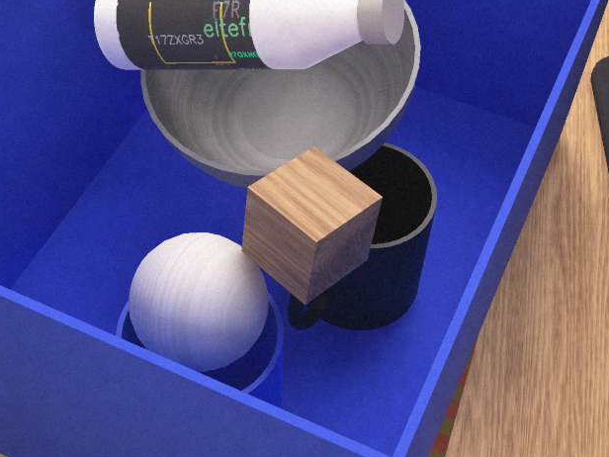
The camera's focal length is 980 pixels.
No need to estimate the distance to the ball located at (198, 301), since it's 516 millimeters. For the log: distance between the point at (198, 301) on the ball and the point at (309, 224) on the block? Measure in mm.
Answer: around 74 millimeters
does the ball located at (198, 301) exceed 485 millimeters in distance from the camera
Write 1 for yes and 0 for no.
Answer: 1
